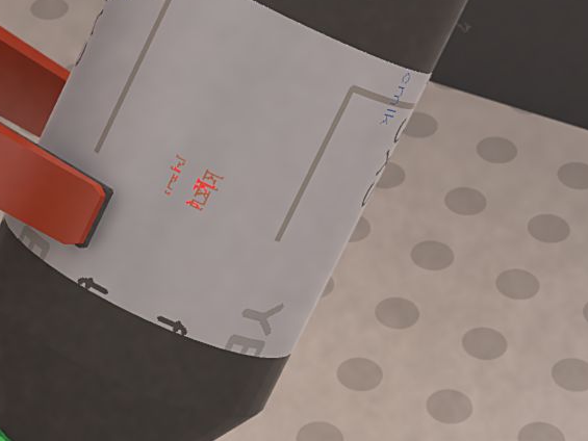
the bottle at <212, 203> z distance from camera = 32.1 cm
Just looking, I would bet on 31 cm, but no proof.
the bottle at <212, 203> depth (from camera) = 32.1 cm
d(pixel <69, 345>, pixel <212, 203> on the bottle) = 3.2 cm
